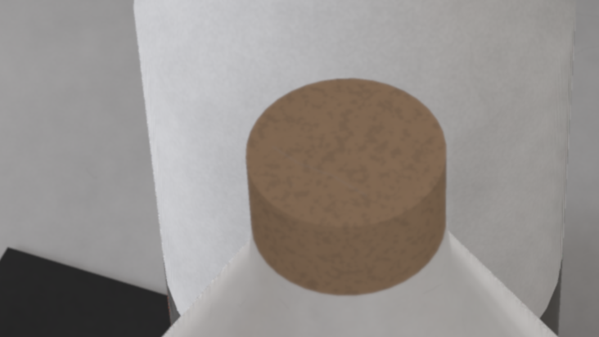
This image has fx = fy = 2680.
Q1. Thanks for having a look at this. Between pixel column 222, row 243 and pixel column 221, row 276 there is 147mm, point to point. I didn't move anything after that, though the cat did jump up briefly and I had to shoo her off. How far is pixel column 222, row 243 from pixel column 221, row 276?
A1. 147mm.

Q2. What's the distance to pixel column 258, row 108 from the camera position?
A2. 705mm.

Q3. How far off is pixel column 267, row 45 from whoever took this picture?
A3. 698mm.

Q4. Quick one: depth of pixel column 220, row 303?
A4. 594mm.

